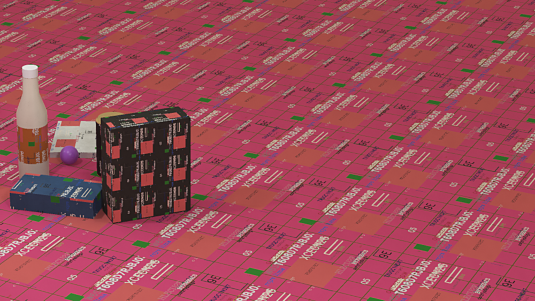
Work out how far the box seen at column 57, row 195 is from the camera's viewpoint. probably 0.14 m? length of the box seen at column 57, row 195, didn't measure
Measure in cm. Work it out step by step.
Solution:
True size ≈ 17.5 cm
Endpoints: (10, 190), (101, 200)
Size in pixels = √((101 - 10)² + (200 - 190)²) = 92 px
Focal length ≈ 1590 px
Depth = focal length × true size / size in pixels = 1590 × 17.5 / 92 = 302.4 cm
